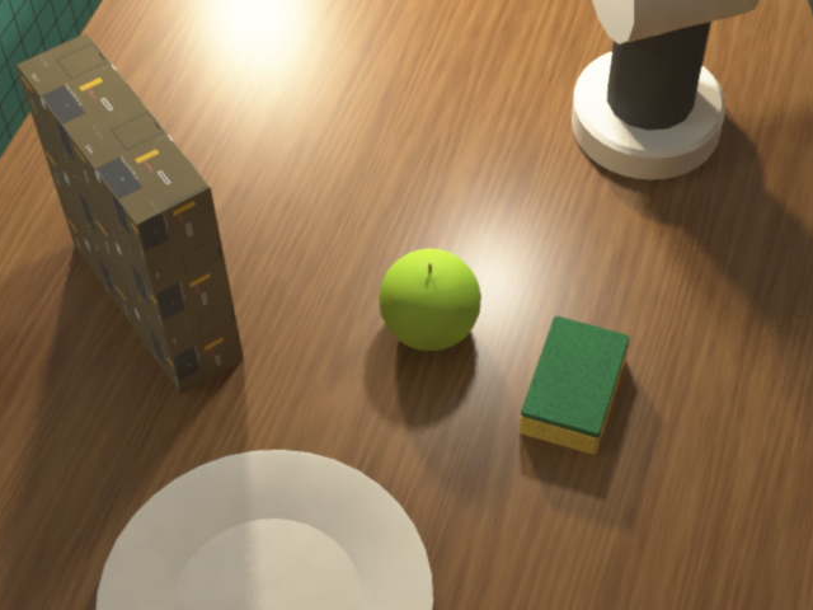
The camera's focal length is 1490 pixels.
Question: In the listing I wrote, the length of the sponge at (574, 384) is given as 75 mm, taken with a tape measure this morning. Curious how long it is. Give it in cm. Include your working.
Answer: Real size = 7.5 cm (your figure)
There's nothing to calculate: the length is 7.5 cm.
